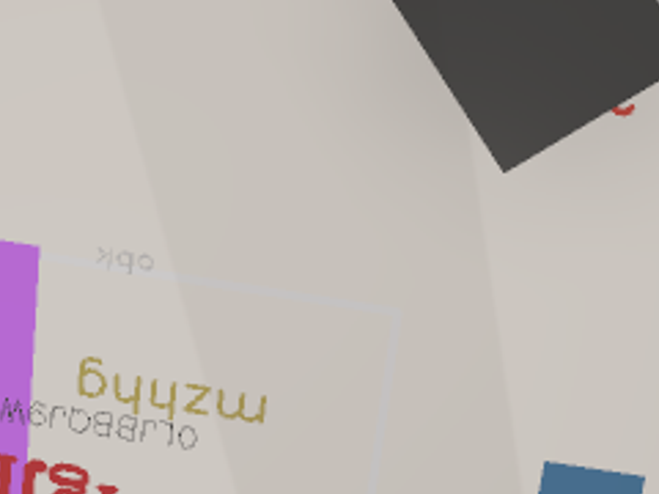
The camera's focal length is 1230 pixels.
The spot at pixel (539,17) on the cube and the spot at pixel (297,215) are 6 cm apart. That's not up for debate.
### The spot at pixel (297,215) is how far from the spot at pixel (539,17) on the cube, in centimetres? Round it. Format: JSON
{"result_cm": 6}

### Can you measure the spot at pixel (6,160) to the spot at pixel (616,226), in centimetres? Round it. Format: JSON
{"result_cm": 10}

